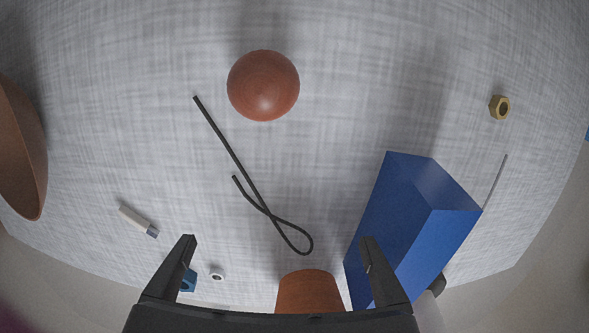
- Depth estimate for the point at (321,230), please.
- 20.2 centimeters
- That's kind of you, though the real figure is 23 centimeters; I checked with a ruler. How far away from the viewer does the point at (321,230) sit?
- 23 centimeters
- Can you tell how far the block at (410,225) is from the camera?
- 13.9 centimeters
